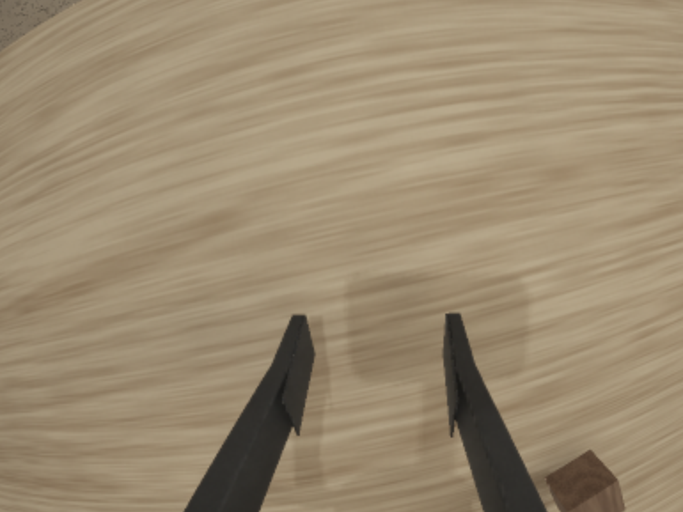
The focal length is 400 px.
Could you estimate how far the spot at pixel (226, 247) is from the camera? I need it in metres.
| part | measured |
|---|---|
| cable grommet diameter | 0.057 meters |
Looks like 0.144 meters.
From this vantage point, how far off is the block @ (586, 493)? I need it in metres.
Estimated at 0.132 meters.
